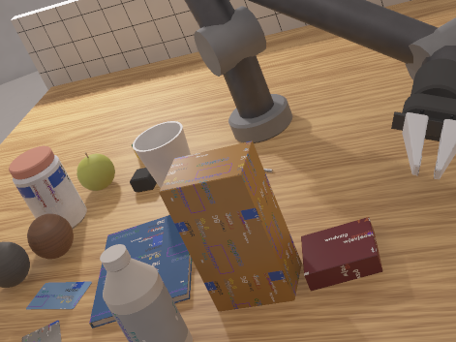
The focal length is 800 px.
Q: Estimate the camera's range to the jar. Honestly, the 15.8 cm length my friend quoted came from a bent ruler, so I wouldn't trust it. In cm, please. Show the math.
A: Physical size: about 11.4 cm
Edges: (25, 152), (64, 217)
Size in the image = sqrt((64 - 25)^2 + (217 - 152)^2) = 76 px
Depth = focal length * physical size / size in the image = 800 * 11.4 / 76 = 120.0 cm
